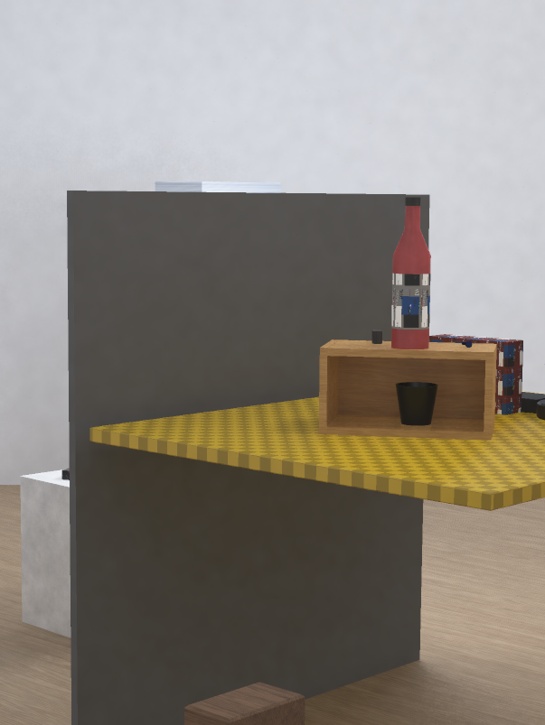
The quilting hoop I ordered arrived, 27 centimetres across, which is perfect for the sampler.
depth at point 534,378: 657 centimetres
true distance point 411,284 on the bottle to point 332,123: 347 centimetres
